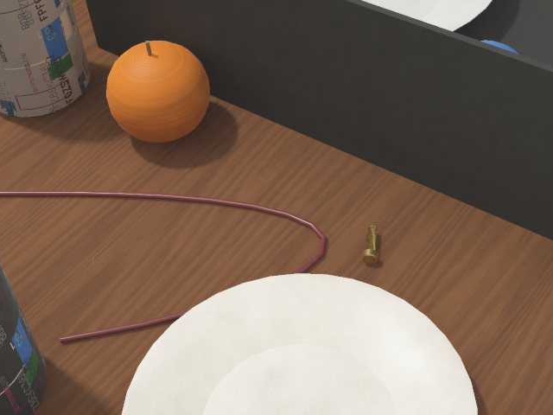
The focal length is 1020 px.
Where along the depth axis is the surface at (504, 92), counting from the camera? 53.3cm
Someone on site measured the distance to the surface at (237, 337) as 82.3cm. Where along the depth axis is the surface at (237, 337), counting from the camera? 82.3cm
